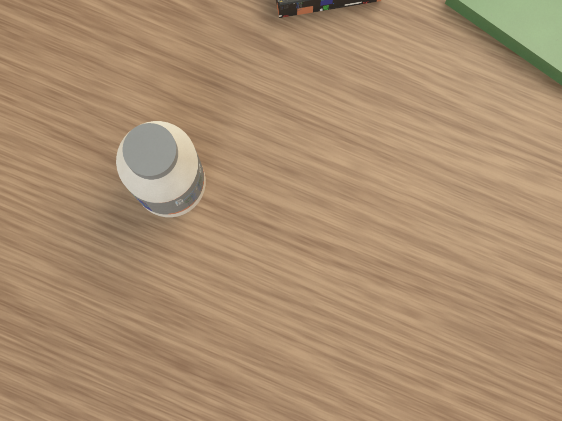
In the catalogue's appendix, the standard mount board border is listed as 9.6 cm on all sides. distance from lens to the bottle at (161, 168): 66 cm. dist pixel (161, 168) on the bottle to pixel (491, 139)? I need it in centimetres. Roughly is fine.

24 cm

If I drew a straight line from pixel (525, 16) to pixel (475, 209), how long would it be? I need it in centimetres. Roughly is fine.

13 cm

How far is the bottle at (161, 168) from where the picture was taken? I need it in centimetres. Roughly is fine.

66 cm

